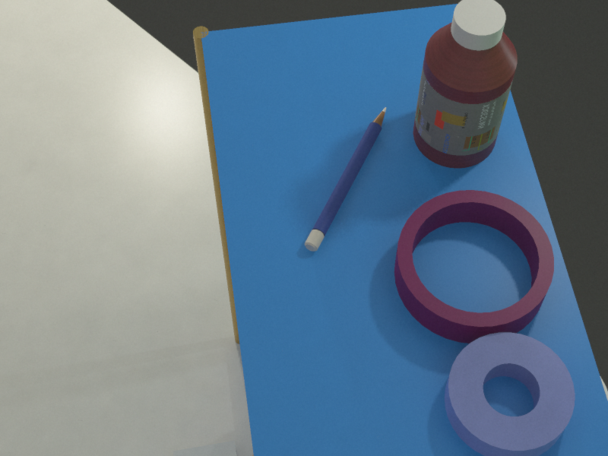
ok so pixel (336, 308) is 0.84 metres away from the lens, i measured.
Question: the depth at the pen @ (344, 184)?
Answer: 0.888 metres from the camera.

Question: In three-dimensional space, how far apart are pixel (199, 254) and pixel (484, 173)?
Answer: I get 0.838 metres.

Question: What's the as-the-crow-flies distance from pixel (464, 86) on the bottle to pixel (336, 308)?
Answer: 0.206 metres

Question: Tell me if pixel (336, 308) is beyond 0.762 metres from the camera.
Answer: Yes.

